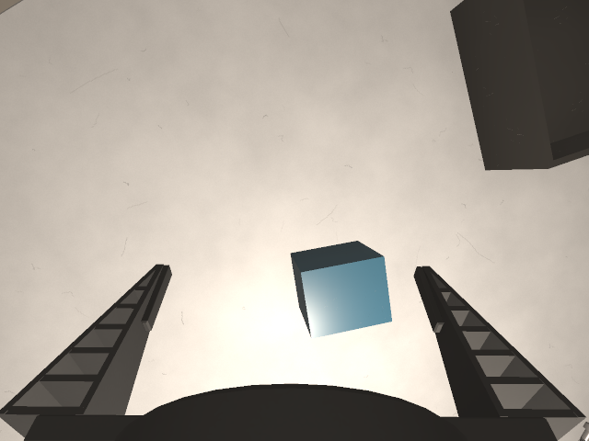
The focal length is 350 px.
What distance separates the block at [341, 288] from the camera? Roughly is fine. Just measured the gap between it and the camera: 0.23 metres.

0.23 metres

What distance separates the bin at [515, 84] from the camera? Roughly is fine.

0.23 metres

